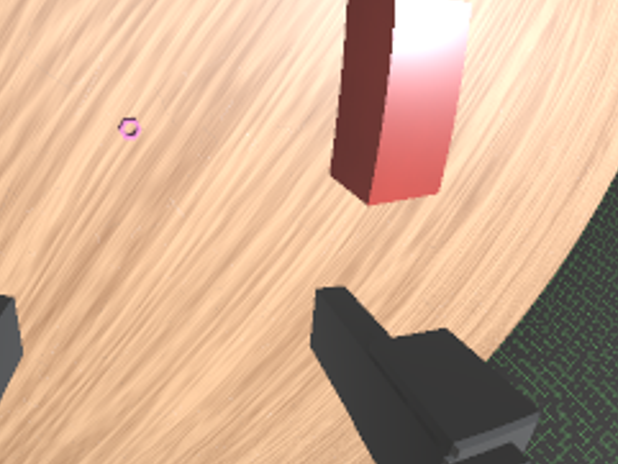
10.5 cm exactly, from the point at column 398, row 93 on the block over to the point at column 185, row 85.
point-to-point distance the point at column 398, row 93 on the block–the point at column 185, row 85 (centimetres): 10.5
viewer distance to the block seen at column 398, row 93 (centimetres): 21.6
